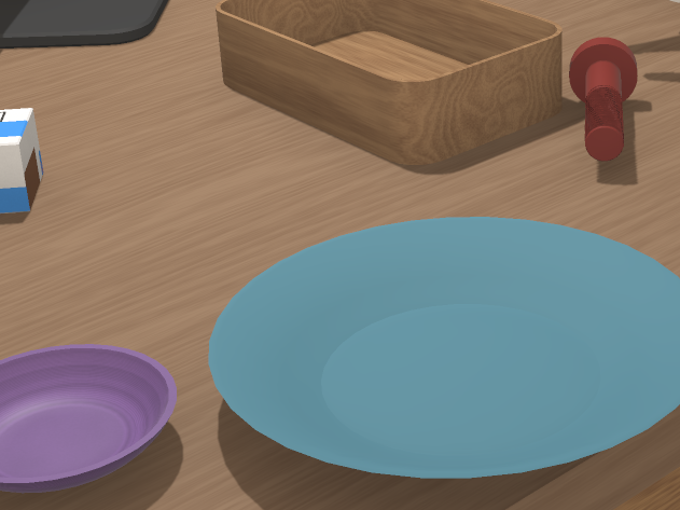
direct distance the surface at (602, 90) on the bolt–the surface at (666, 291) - 206 mm.
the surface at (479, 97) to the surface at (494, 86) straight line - 11 mm.
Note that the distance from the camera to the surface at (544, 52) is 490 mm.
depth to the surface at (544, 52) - 490 mm.
